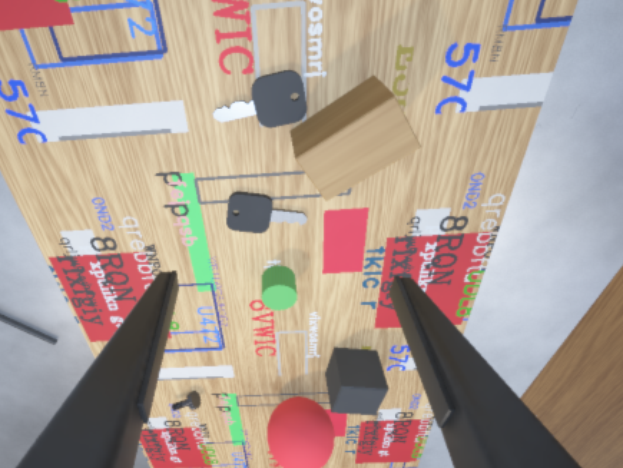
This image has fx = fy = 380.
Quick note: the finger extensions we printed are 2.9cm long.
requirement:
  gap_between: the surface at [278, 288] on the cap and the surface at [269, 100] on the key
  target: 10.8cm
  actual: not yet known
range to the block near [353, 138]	16.6cm.
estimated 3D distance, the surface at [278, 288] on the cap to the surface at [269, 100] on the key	11.4cm.
